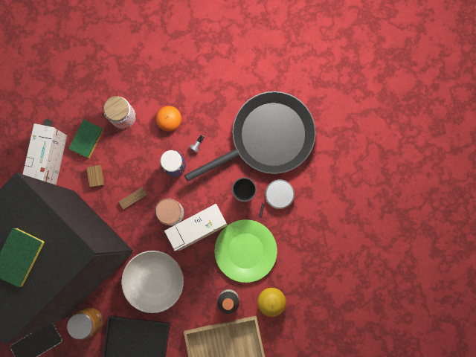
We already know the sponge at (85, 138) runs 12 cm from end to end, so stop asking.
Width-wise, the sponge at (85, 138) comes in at 8 cm.
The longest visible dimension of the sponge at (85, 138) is 12 cm.
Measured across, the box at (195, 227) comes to 8 cm.
